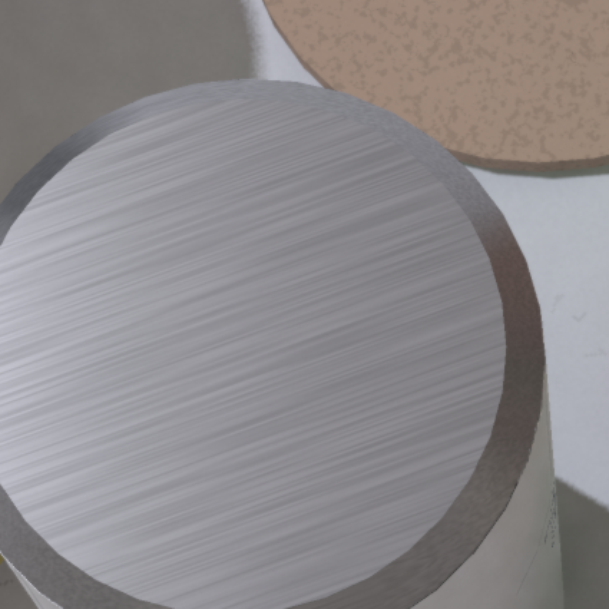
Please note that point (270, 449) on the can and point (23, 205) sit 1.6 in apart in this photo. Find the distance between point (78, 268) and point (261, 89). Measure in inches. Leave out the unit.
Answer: 1.2
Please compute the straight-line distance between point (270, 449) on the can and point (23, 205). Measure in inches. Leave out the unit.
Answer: 1.6
